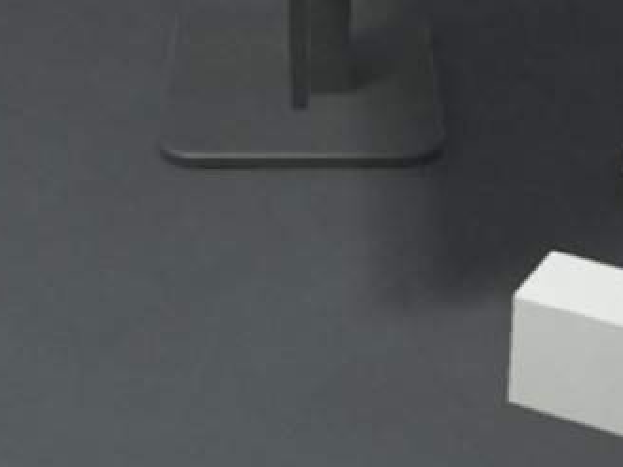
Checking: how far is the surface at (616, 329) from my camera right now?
Close to 83 centimeters.
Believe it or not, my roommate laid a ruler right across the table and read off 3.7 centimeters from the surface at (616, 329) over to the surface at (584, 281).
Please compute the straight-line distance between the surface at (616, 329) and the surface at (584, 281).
According to the information above, 3.7 centimeters.
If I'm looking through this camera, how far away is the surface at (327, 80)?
114.5 centimeters from the camera.
